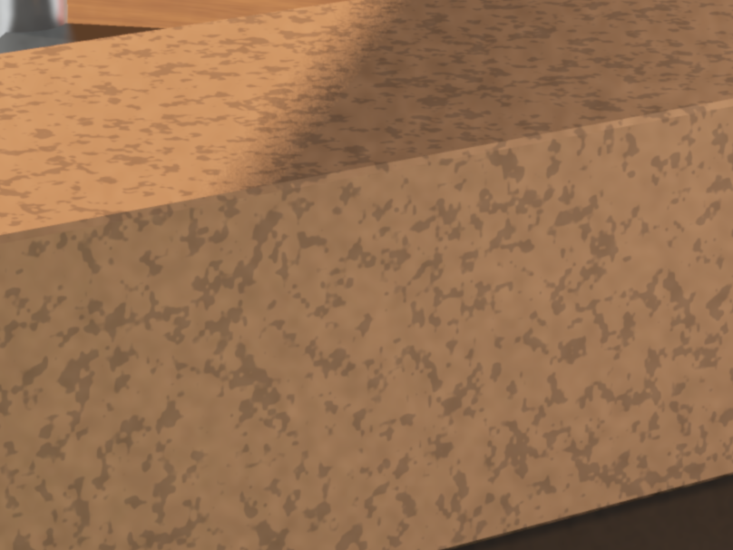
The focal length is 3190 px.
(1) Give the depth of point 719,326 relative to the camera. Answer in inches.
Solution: The distance from the camera to point 719,326 is 17.4 inches.
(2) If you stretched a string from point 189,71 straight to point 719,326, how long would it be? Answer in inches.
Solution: The distance from point 189,71 to point 719,326 is 3.2 inches.
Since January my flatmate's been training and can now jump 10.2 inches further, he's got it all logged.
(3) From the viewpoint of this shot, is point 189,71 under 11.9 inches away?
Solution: no
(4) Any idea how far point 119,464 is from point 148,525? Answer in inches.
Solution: As the crow flies, point 119,464 to point 148,525 is 0.4 inches.
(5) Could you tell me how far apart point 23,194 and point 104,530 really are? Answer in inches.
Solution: The Euclidean distance from point 23,194 to point 104,530 measures 1.7 inches.
